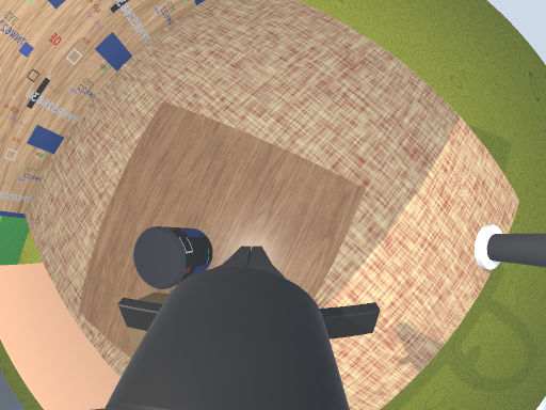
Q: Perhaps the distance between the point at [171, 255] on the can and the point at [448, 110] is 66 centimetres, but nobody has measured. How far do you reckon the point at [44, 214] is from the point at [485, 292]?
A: 197.7 centimetres
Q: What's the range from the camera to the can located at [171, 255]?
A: 23.1 centimetres
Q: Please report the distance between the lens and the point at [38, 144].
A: 32.5 centimetres
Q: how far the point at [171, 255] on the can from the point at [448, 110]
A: 55.7 centimetres
